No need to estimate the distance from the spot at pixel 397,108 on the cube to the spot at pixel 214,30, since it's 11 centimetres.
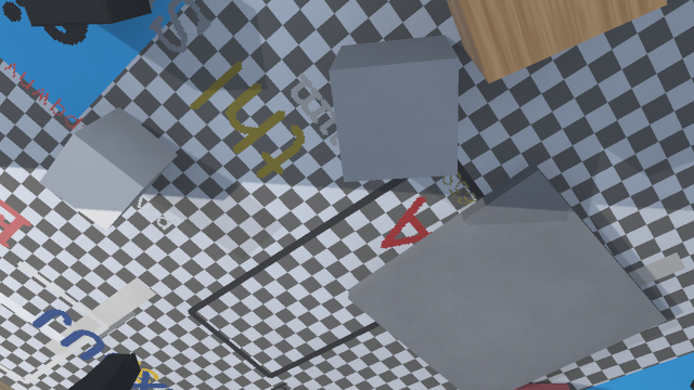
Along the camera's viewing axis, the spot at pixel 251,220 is 28 centimetres out.
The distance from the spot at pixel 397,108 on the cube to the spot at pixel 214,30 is 11 centimetres.
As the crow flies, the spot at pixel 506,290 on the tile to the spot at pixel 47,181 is 28 centimetres.
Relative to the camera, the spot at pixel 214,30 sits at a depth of 22 centimetres.
